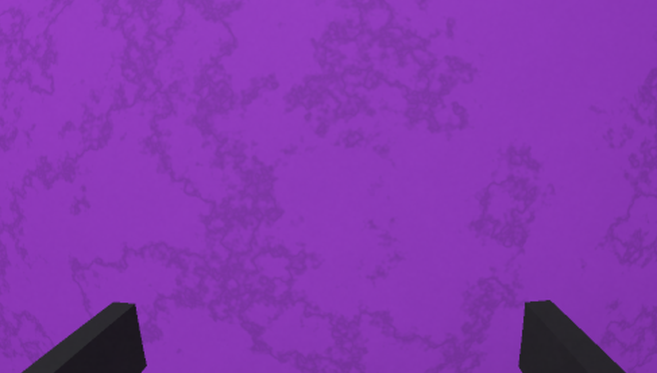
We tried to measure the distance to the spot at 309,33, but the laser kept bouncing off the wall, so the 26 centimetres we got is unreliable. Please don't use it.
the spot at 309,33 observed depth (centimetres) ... 21
